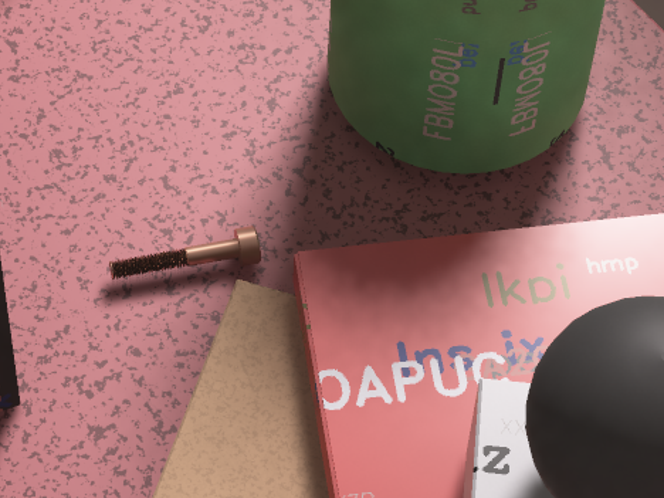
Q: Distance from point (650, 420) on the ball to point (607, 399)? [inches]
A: 0.4 inches.
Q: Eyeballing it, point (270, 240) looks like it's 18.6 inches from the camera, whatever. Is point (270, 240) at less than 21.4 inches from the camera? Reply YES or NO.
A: NO.
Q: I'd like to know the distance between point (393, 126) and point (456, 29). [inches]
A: 2.2 inches.
